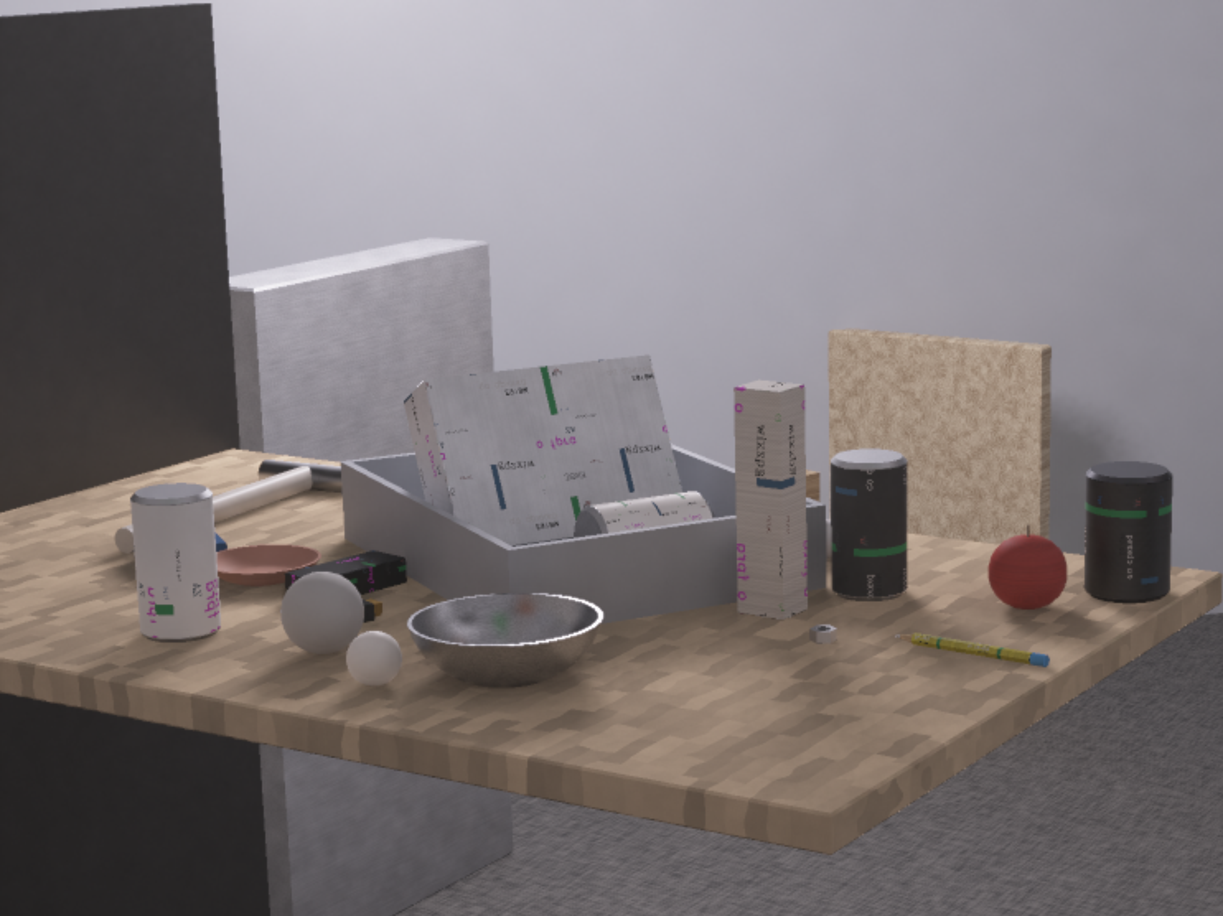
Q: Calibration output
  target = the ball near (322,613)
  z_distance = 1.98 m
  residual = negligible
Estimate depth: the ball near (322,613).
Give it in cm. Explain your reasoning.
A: Distance from the camera: about 198.0 cm (from the question)
So the depth is 198.0 cm.
